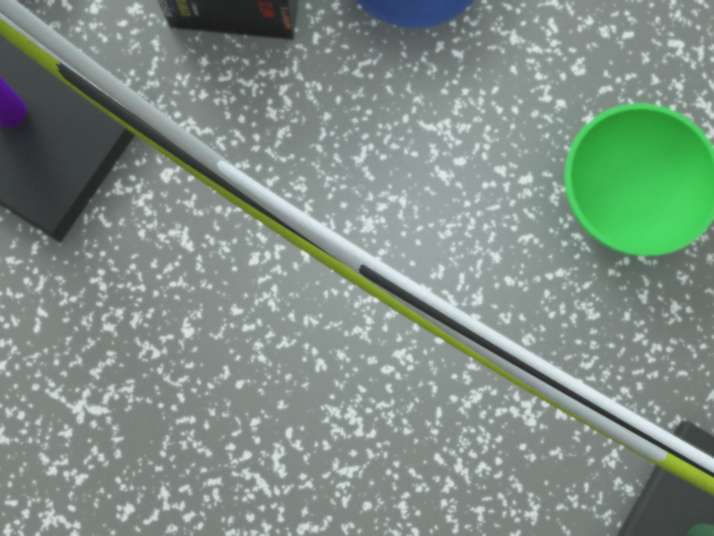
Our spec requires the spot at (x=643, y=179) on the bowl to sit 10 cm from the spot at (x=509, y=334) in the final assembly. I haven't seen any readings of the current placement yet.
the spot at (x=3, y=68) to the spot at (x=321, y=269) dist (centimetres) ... 21
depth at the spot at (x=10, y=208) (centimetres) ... 53
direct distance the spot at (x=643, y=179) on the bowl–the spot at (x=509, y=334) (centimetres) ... 11
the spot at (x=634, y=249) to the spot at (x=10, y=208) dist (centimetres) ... 33
